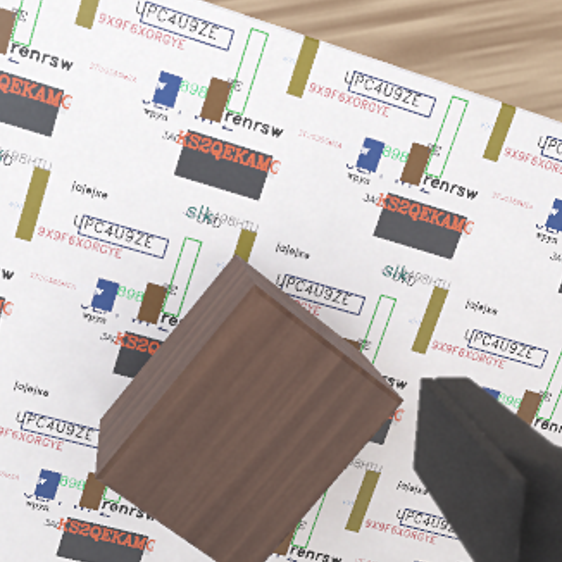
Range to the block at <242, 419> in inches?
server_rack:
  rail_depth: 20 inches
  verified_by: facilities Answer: 7
